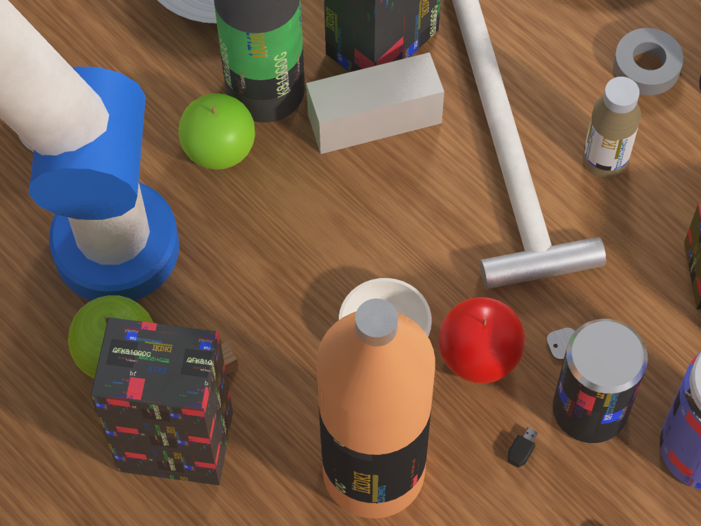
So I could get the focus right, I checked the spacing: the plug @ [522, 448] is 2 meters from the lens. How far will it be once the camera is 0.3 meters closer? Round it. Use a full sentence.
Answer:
That would be 1.7 meters.
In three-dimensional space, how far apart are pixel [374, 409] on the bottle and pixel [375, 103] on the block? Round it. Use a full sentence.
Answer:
Going straight from pixel [374, 409] on the bottle to pixel [375, 103] on the block covers 0.6 meters.
